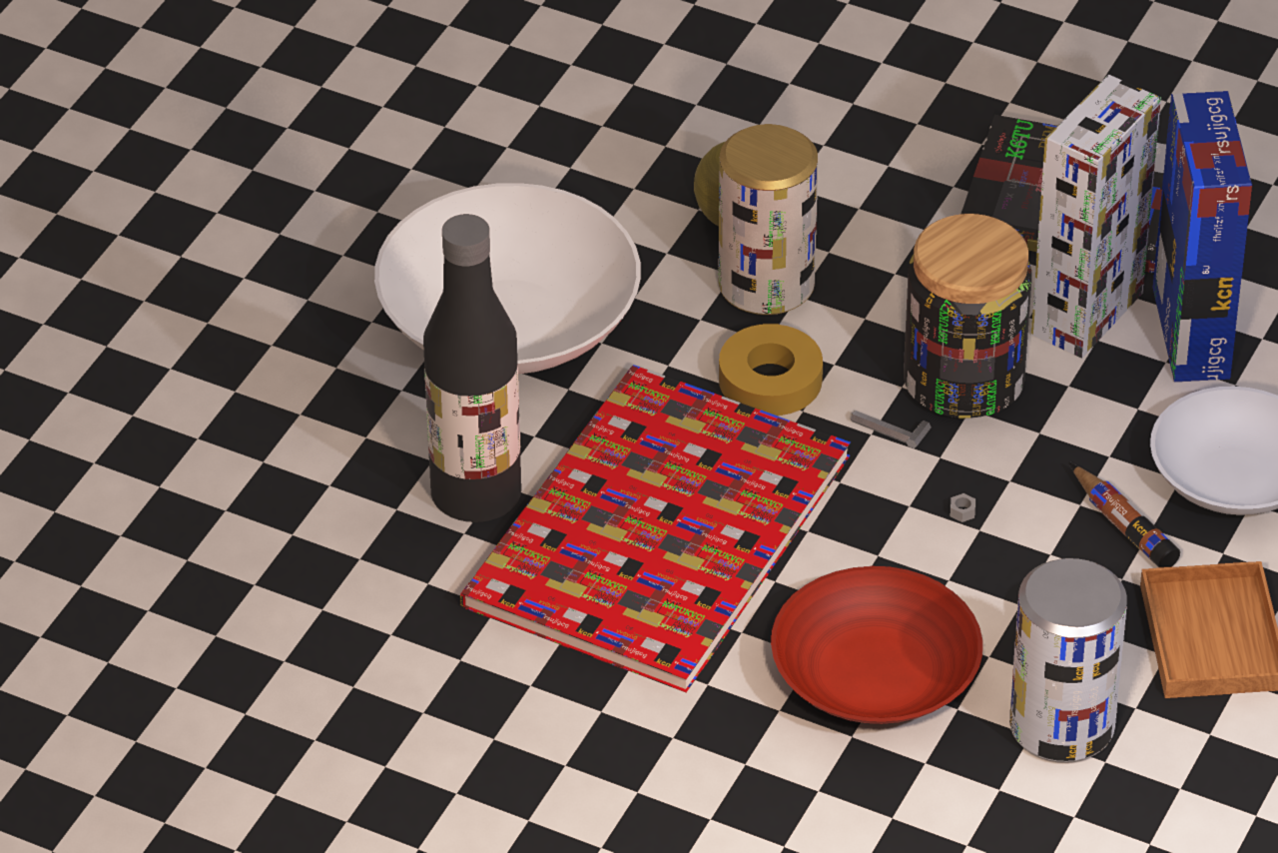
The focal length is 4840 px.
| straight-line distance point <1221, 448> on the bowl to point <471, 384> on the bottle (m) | 0.51 |
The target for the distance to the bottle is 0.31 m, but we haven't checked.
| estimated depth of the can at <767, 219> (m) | 3.24 |
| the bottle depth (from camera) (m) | 3.08 |
